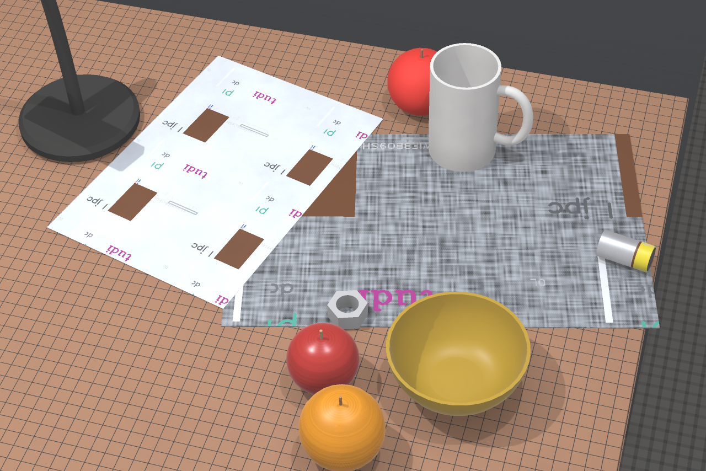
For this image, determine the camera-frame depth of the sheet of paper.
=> 1.42 m
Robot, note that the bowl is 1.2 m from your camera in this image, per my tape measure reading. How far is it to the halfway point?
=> 0.6 m
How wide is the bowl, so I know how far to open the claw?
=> 0.12 m
